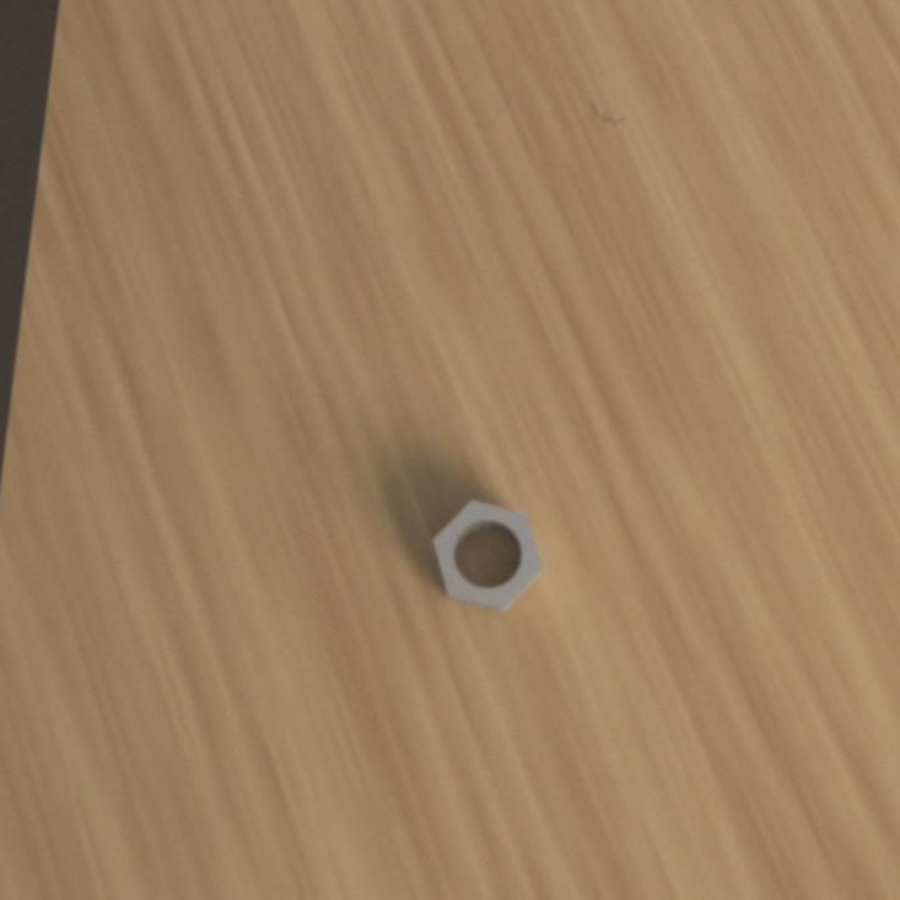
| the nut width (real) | 1.5cm |
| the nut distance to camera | 19.7cm |
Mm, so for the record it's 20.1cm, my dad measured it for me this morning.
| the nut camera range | 20.1cm |
